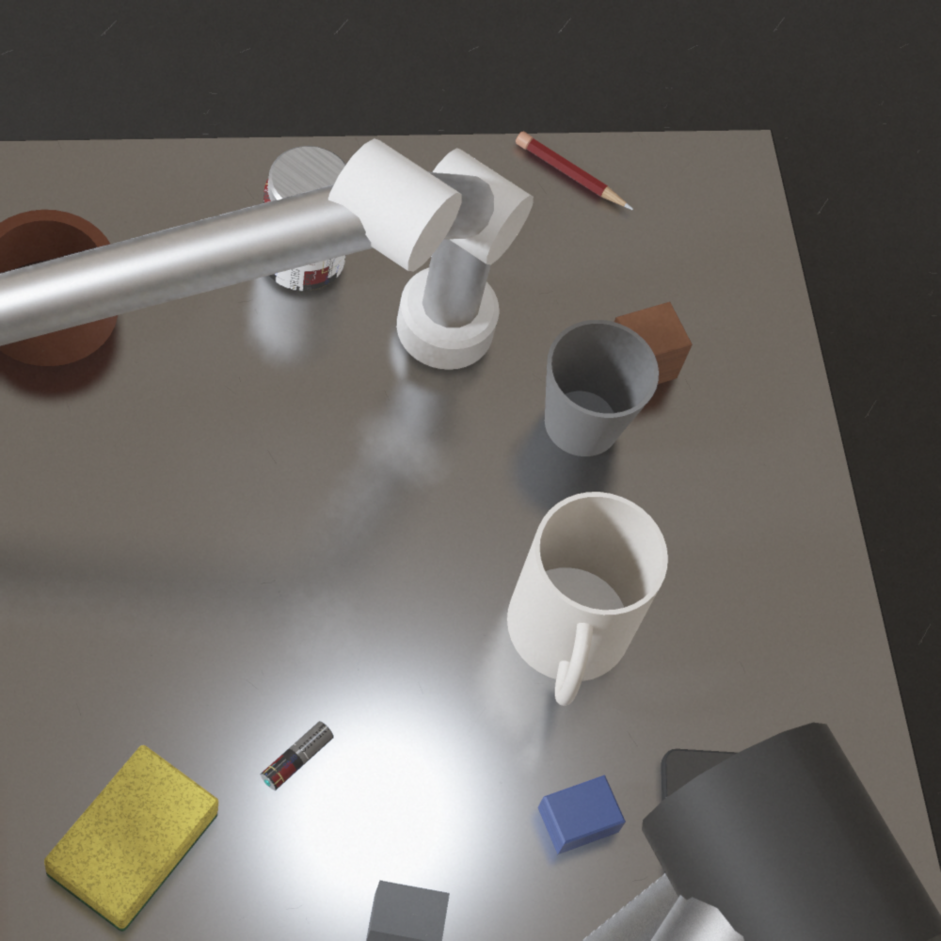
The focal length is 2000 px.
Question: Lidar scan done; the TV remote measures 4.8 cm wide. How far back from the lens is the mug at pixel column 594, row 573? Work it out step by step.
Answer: True size: about 7.9 cm
Edges: (524, 565), (638, 625)
Size in pixels = sqrt((638 - 524)^2 + (625 - 565)^2) = 129 px
Distance from the camera = focal length * true size / size in pixels = 2000 * 7.9 / 129 = 122.5 cm
